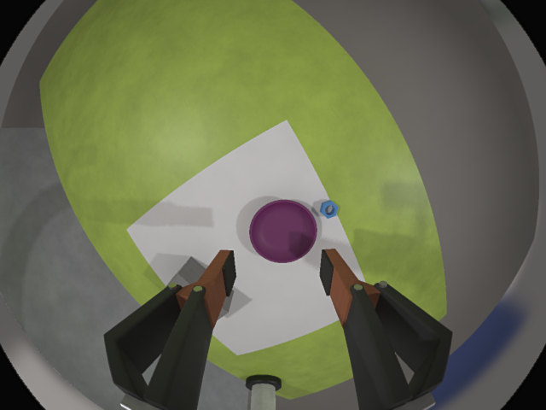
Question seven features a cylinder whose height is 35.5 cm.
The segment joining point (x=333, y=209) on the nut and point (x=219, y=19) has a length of 31.6 cm.
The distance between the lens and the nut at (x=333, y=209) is 23.1 cm.
